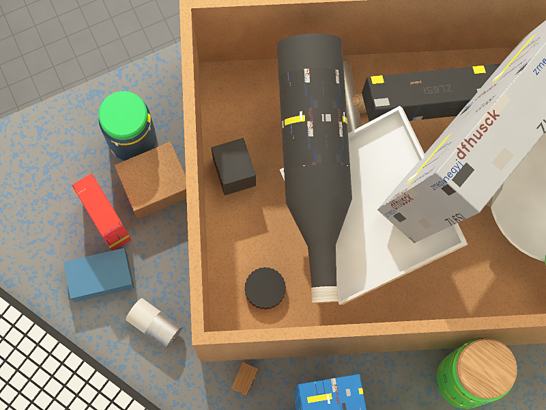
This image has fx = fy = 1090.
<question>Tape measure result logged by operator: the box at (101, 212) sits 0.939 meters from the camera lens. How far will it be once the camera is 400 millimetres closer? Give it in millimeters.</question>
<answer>That comes to 539 millimetres.</answer>
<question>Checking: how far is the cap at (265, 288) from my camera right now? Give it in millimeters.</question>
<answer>974 millimetres.</answer>
